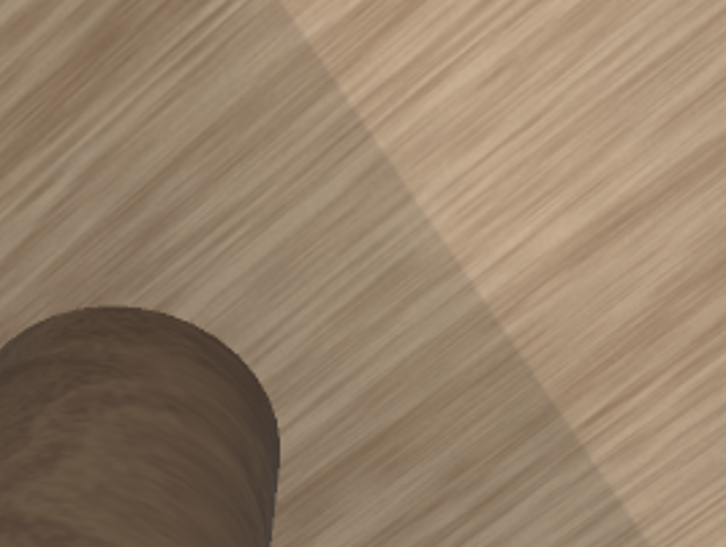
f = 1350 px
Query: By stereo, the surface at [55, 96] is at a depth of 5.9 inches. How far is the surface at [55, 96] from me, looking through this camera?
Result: That's 5.9 inches.
